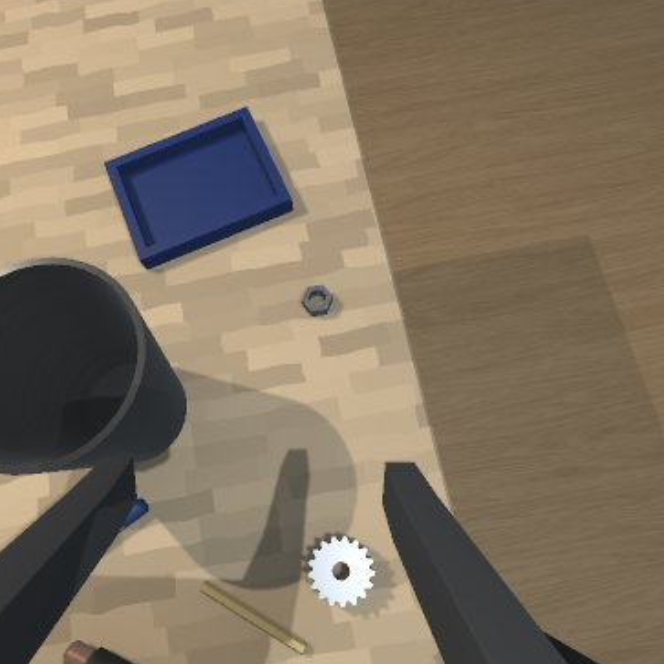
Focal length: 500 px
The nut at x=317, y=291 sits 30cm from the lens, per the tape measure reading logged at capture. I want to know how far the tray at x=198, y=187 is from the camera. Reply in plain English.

32.9cm.

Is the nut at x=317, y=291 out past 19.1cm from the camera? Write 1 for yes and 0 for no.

1

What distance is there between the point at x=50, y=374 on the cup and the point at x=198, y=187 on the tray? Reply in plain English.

I get 15.3cm.

